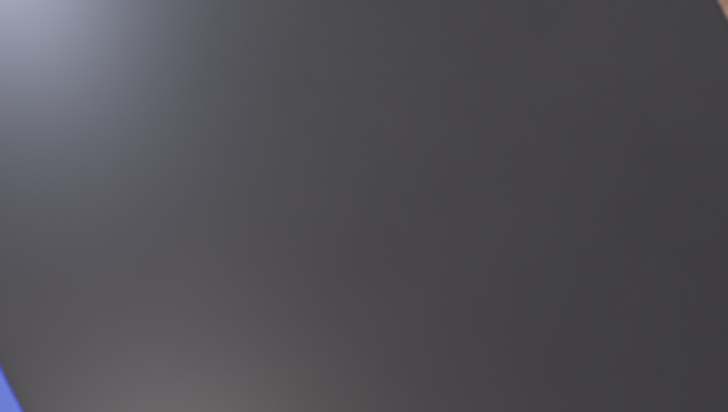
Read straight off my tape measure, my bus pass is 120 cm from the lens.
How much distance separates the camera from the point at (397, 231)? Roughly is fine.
16 cm
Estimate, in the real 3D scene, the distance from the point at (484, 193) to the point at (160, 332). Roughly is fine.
9 cm
